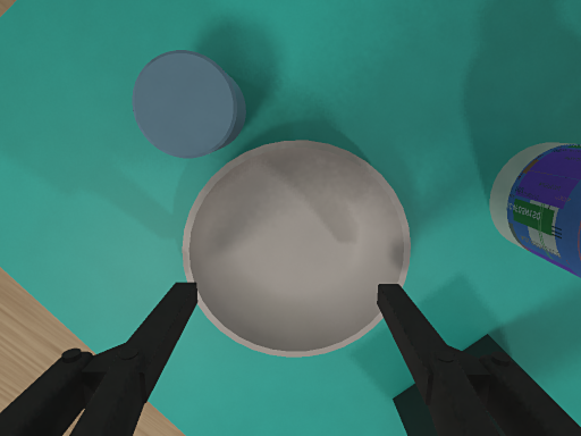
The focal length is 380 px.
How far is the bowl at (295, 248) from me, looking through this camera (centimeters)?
18.8 cm
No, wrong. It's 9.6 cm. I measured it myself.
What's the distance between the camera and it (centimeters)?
9.6 cm
